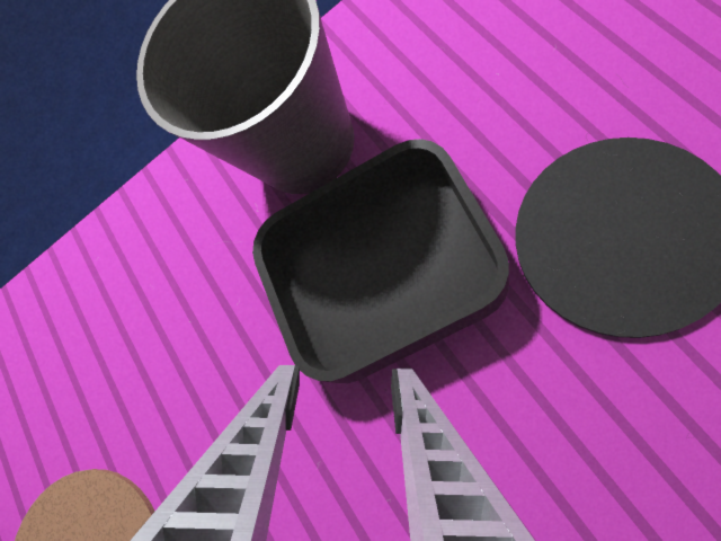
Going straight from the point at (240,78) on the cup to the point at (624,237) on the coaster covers 200 millimeters.
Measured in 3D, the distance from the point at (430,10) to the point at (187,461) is 273 millimeters.
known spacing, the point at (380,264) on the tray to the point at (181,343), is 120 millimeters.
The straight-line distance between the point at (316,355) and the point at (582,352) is 124 millimeters.
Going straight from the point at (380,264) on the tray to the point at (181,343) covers 120 millimeters.
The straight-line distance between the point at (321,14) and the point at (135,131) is 596 millimeters.
